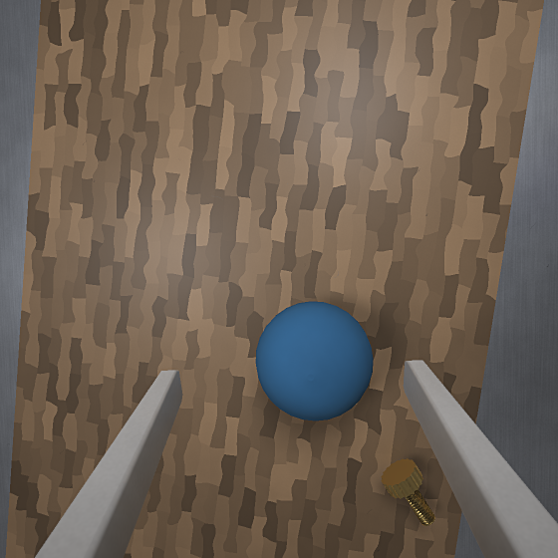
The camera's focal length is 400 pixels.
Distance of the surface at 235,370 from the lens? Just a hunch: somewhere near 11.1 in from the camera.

10.6 in or so.

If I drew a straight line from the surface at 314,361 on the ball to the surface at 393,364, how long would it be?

Looks like 3.3 in.

